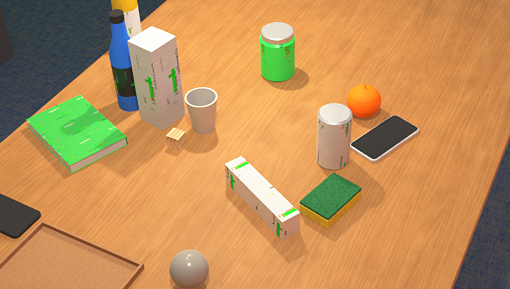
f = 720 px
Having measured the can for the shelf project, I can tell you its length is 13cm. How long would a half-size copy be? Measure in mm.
It works out to 65 millimetres.
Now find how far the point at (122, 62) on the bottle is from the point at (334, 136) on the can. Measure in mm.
It comes to 466 millimetres.
